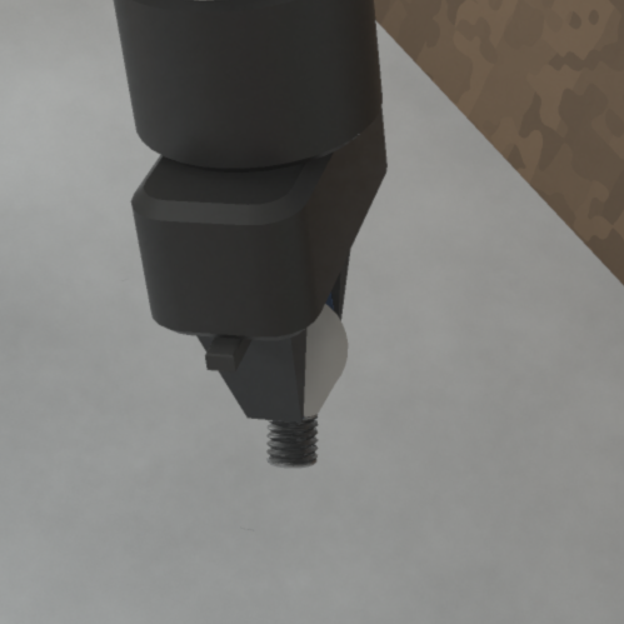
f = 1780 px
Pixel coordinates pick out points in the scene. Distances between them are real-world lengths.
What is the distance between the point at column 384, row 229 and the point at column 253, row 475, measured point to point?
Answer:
17.7 centimeters
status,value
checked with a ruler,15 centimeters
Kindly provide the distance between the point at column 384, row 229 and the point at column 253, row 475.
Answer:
15 centimeters
